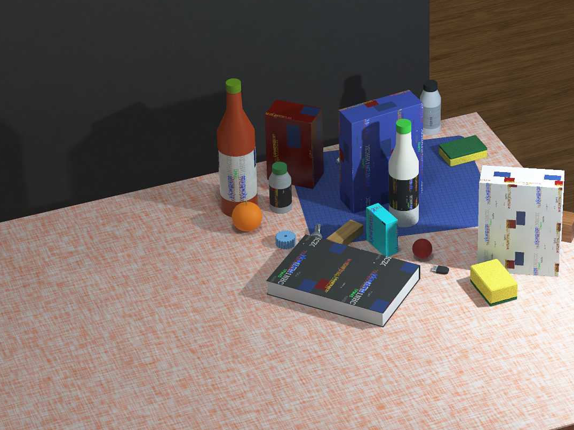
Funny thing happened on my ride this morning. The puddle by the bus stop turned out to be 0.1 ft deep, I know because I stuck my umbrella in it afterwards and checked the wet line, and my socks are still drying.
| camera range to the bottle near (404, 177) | 15 ft |
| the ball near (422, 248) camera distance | 15 ft |
